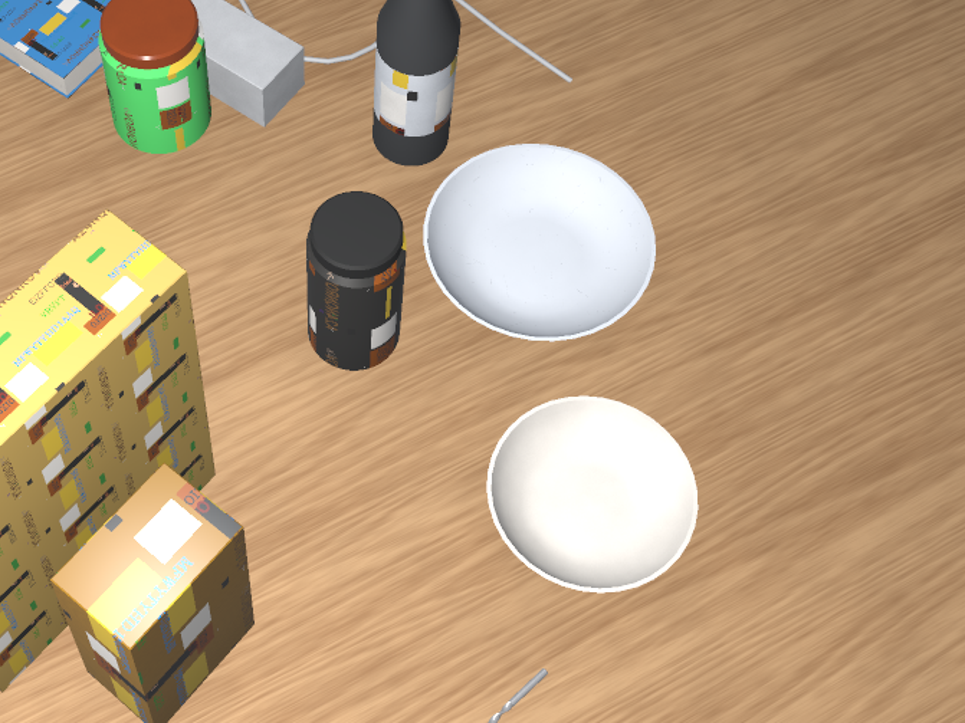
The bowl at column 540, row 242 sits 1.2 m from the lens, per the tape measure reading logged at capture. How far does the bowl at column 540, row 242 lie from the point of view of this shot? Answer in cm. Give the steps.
Distance = 120.0 cm, as given
Answer: 120.0 cm
